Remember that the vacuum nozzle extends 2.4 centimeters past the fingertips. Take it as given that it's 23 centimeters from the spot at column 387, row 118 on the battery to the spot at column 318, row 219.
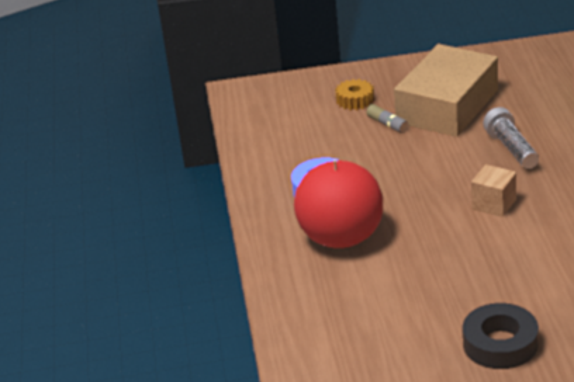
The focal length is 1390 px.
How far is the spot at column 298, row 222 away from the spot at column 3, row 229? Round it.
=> I get 177 centimeters.
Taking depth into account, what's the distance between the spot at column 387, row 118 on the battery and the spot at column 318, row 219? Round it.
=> Using the given value, 23 centimeters.
